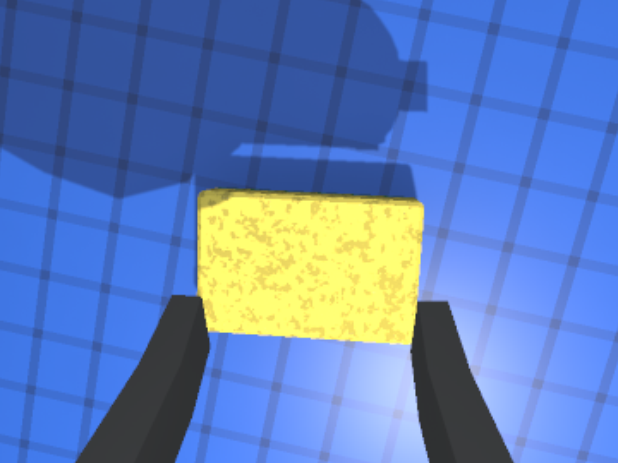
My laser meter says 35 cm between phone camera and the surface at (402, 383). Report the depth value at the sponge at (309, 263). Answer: 30.9 cm
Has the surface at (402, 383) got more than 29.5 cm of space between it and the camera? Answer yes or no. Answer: Yes
